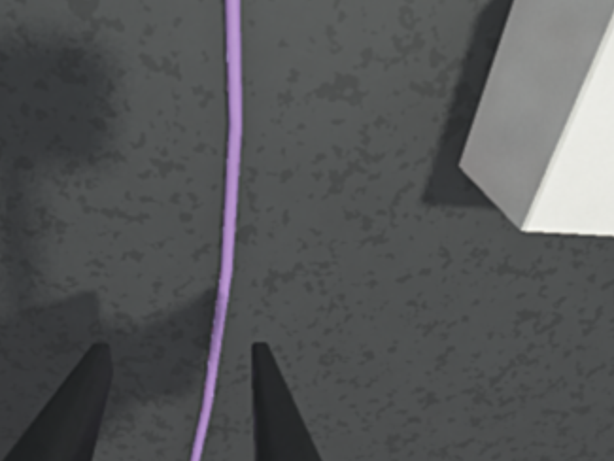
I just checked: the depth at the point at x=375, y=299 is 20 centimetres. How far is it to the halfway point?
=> 10 centimetres
